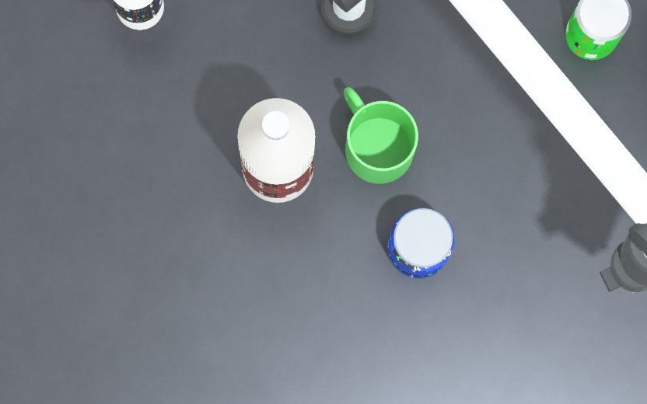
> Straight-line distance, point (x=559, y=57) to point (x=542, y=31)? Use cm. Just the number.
4
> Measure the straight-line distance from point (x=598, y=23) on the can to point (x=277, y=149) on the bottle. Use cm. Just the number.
45
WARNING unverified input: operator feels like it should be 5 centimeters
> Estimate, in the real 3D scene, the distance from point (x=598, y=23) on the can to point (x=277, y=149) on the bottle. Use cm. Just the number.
45
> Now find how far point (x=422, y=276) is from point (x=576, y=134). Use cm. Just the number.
60
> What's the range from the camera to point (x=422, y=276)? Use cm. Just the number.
283
